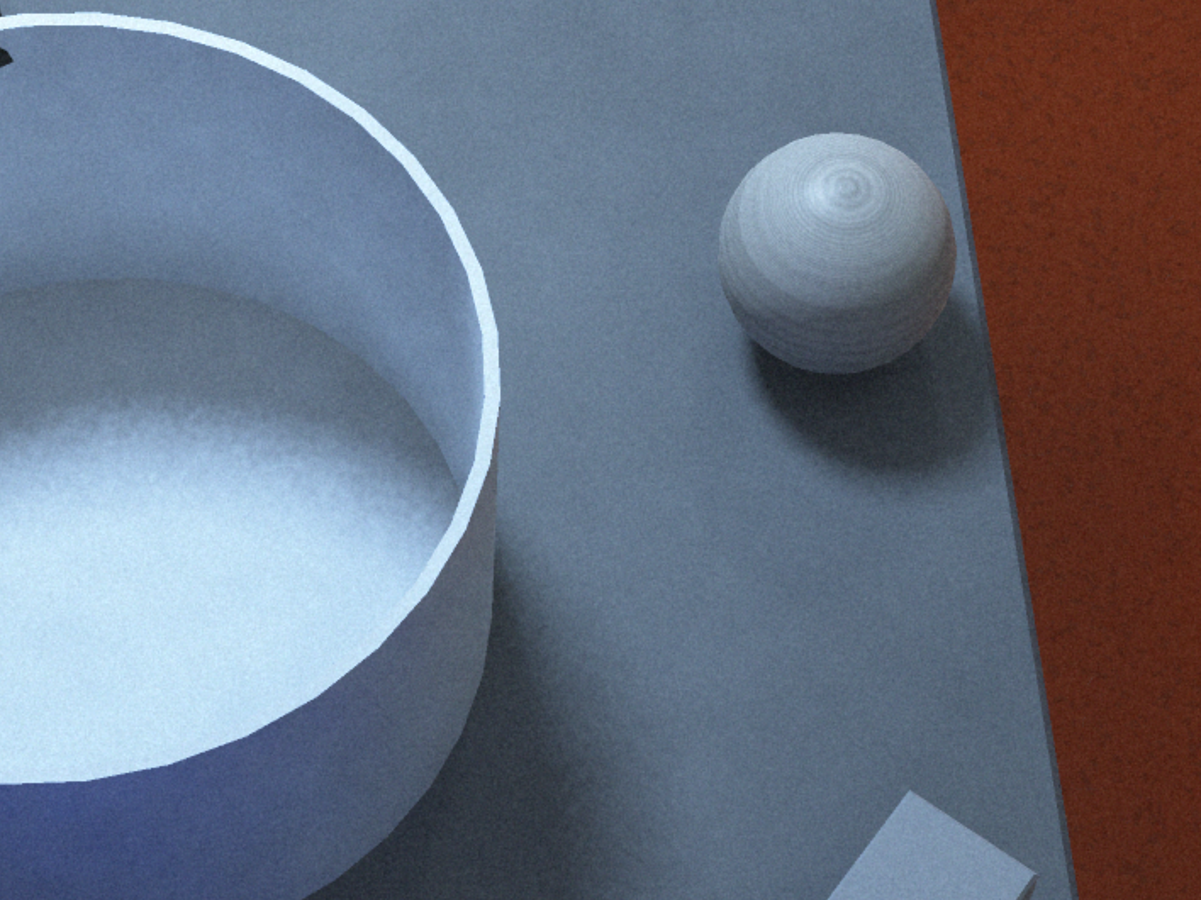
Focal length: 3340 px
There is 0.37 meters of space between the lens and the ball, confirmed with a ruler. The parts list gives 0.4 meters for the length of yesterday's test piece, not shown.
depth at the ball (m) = 0.37
